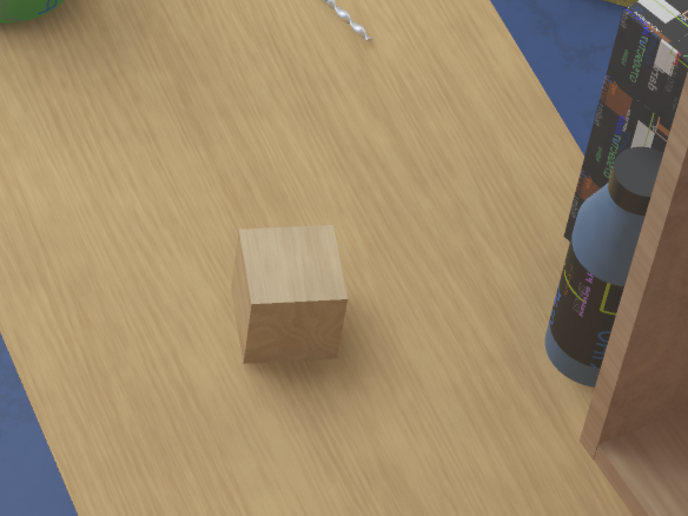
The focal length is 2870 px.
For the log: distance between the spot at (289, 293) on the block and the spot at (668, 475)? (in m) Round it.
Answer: 0.2
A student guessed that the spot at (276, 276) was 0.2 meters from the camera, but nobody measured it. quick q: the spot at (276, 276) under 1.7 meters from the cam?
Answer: Yes
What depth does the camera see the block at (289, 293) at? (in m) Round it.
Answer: 1.3
